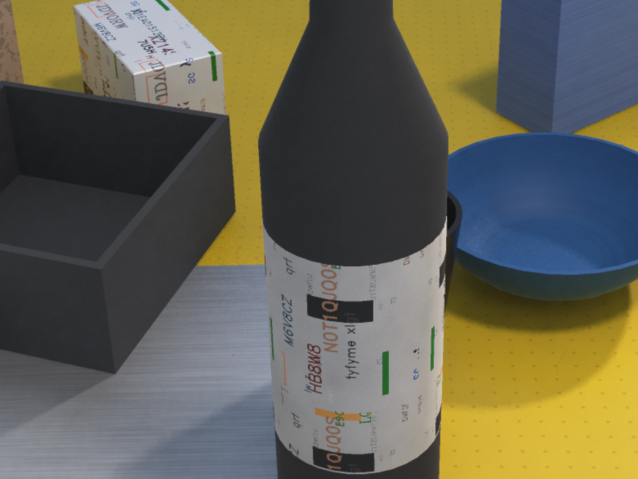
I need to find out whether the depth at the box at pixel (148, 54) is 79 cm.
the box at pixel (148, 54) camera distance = 89.4 cm
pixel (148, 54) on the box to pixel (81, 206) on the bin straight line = 10.7 cm
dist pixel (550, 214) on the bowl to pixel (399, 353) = 29.2 cm
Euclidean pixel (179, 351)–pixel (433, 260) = 22.4 cm
